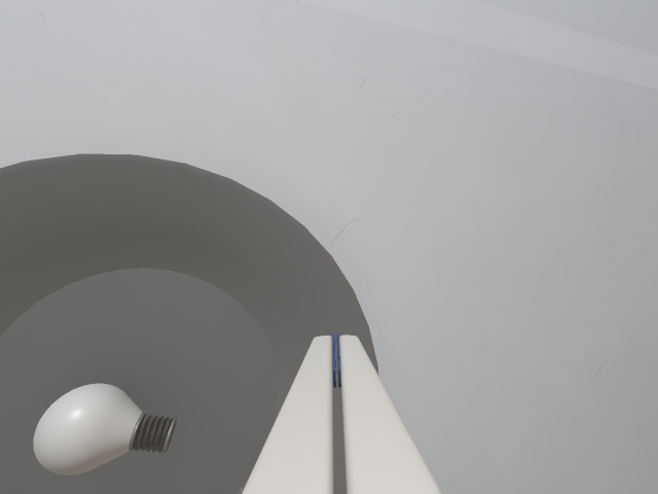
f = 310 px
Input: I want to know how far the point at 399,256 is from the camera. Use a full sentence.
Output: The point at 399,256 sits 18.3 centimetres from the camera.
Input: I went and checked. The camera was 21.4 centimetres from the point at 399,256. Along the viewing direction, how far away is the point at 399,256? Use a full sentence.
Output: Measured from the camera, the point at 399,256 is 21.4 centimetres away.
